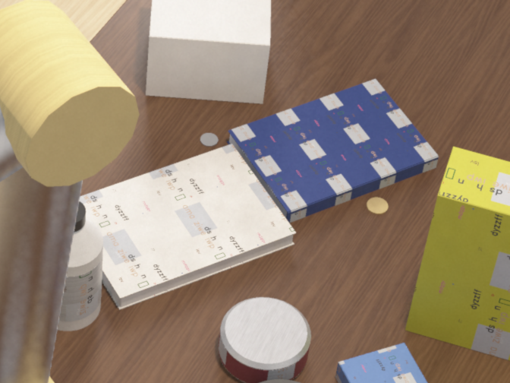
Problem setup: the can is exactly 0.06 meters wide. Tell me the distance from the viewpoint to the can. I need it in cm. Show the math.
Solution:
Physical size ≈ 6.0 cm (given)
Opposite edges: (218, 341), (310, 341)
Size in the image = 310 - 218 = 92 px
Focal length ≈ 1880 px
Distance = focal length × physical size / size in the image = 1880 × 6.0 / 92 = 122.6 cm
